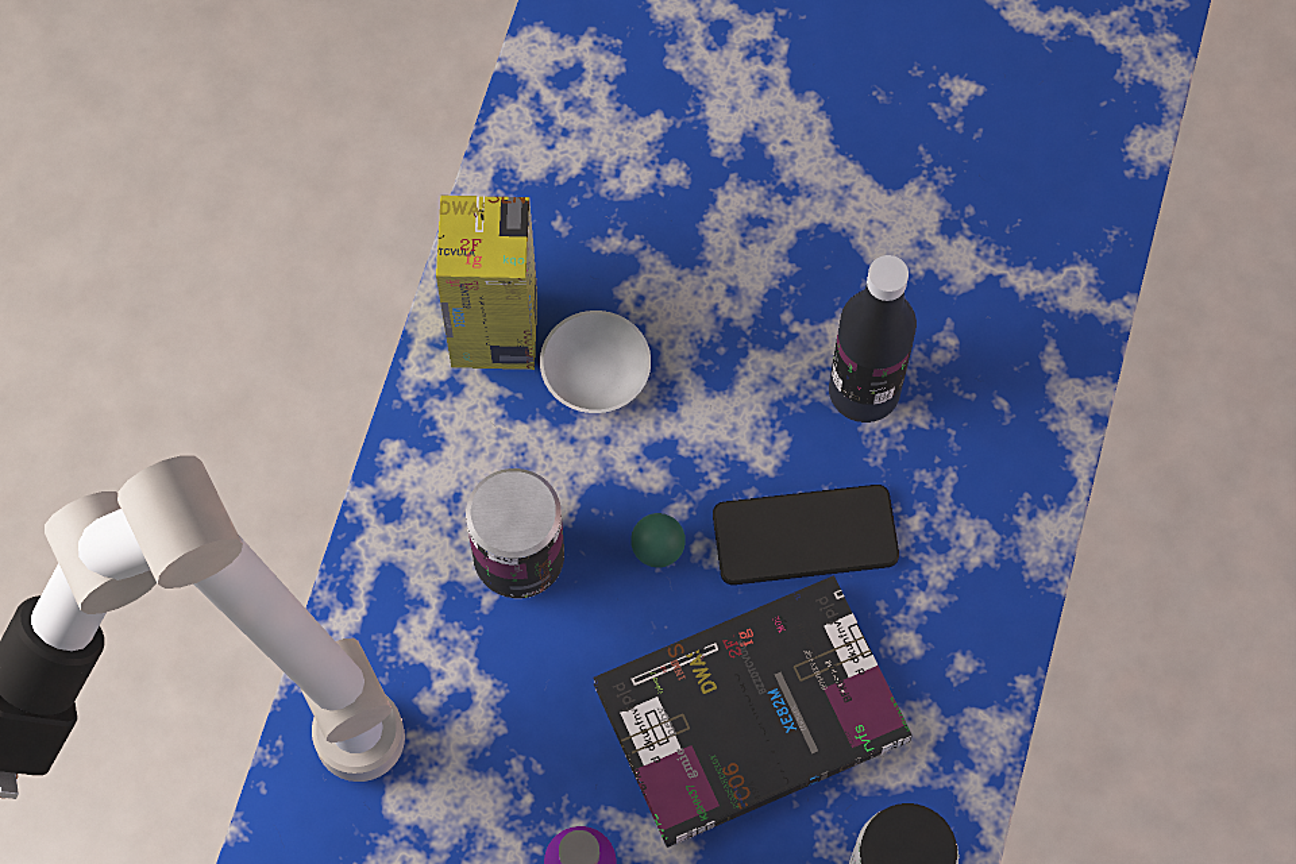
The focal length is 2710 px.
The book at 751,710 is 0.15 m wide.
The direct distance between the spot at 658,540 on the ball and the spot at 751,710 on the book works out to 0.16 m.
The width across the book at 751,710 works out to 0.15 m.
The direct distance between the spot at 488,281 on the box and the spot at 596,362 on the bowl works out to 0.2 m.
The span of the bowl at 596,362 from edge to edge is 0.09 m.
